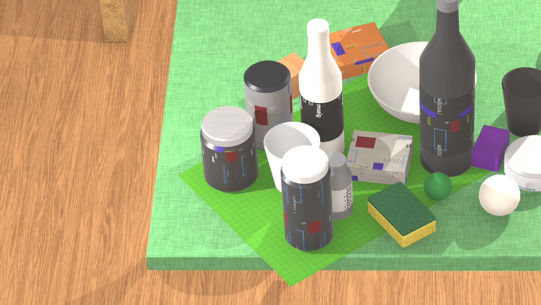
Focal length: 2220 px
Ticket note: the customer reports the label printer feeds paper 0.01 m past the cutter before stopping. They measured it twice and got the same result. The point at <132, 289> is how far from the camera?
3.92 m.
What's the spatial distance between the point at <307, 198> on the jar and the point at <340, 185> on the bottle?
0.09 m.
